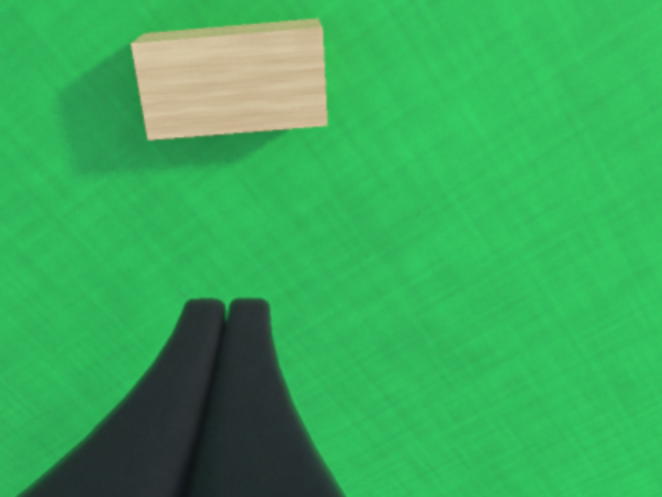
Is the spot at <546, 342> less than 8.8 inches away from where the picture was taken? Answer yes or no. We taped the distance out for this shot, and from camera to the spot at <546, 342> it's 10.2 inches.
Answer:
no
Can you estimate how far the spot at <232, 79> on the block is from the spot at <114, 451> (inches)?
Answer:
5.1
